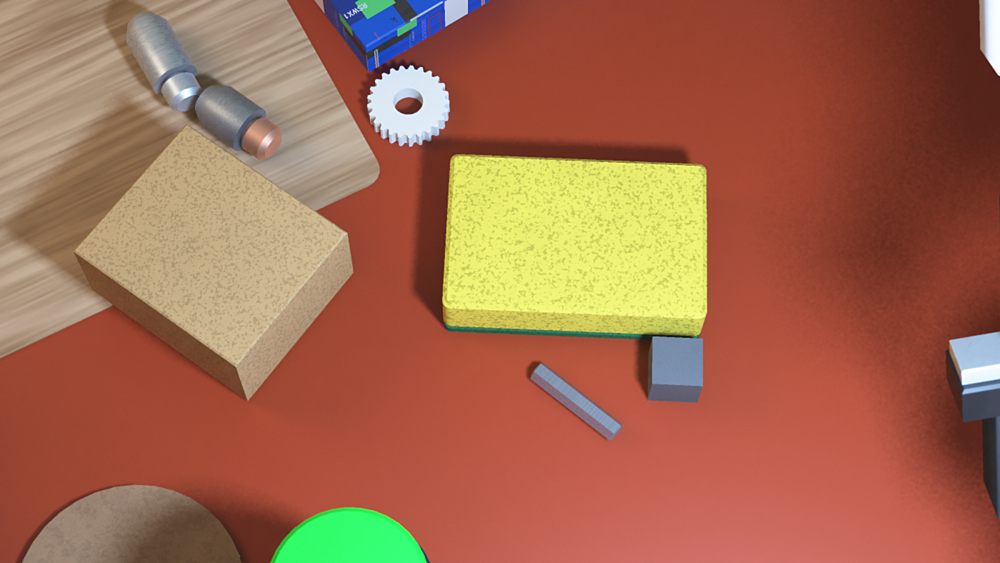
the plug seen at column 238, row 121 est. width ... 2 cm
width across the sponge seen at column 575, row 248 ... 8 cm
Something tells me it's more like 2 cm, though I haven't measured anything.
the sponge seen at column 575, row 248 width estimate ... 8 cm
